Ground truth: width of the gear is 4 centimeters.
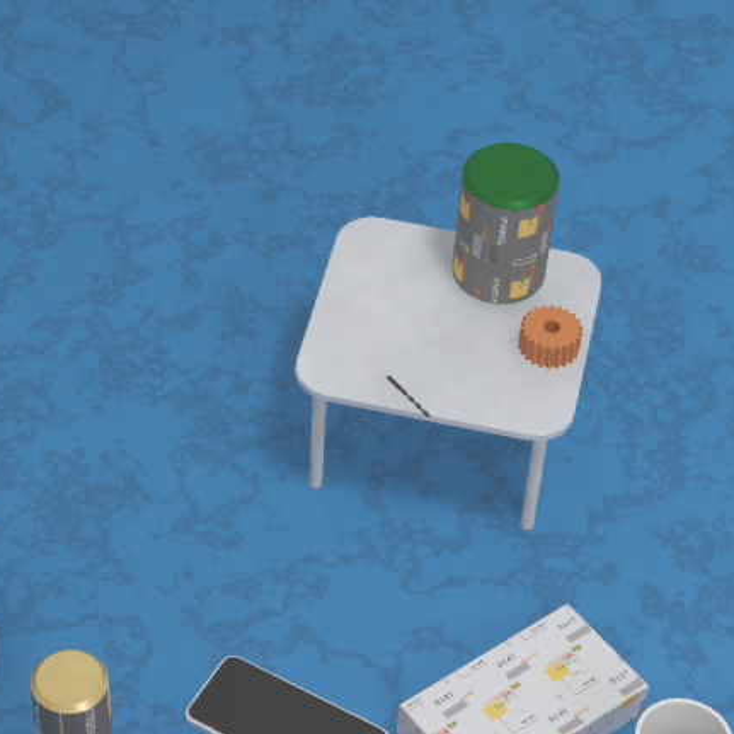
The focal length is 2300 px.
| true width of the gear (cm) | 4 |
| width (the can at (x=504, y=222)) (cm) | 6 |
